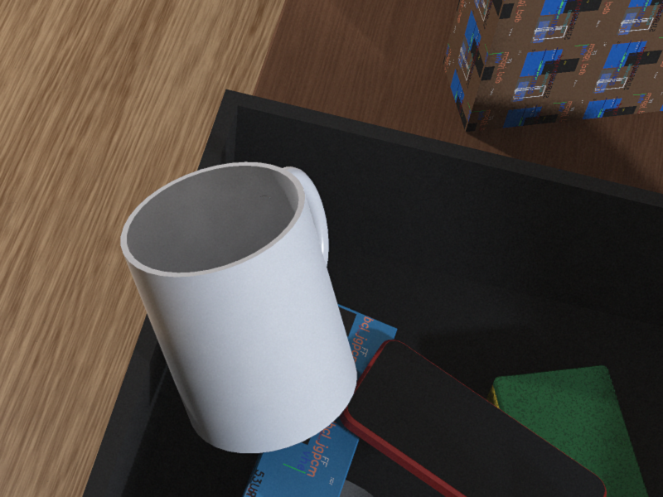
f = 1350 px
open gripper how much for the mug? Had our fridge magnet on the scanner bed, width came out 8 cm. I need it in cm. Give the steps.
Distance from the camera ~ 64.7 cm
Edges: (159, 342), (328, 274)
Apparent span = sqrt((328 - 159)**2 + (342 - 274)**2) = 182 px
Actual span = distance from the camera * apparent span / focal length = 64.7 * 182 / 1350 = 8.7 cm
